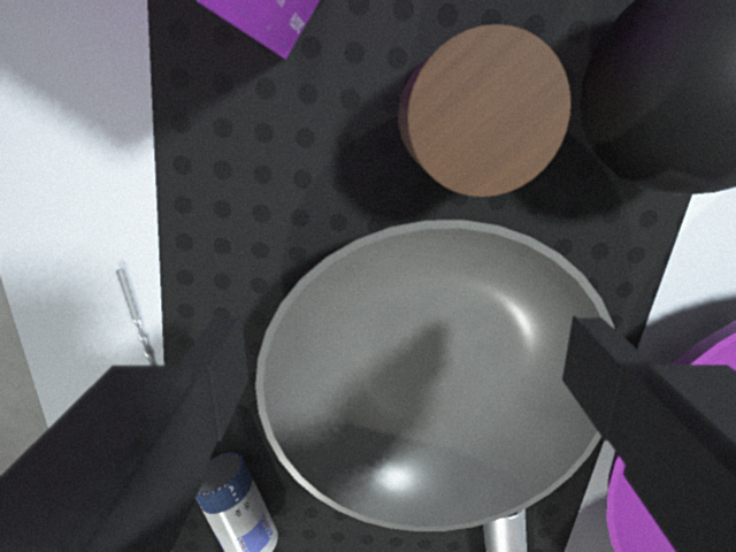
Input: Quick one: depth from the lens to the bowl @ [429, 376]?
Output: 21cm
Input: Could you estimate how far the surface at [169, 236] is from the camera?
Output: 19.1cm
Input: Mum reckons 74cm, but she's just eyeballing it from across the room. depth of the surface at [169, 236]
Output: 19.1cm
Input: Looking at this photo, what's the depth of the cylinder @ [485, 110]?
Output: 13.2cm
